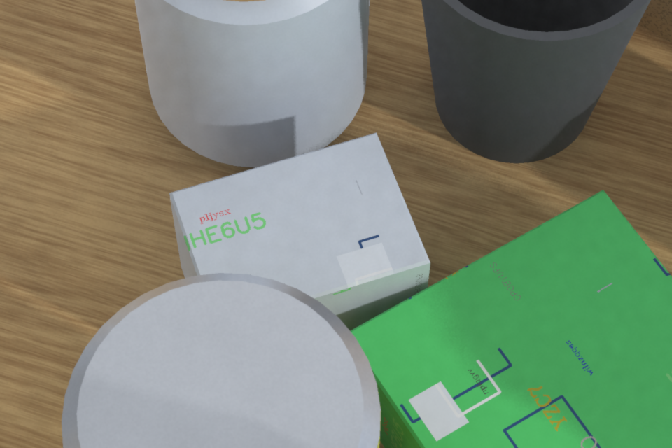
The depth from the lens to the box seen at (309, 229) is 48.7 centimeters.
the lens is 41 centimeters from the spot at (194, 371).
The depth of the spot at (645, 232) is 55.7 centimeters.
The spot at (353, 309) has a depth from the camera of 50.6 centimeters.
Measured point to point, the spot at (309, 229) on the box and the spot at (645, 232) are 12.2 centimeters apart.
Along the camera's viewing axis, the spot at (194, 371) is 41 centimeters out.
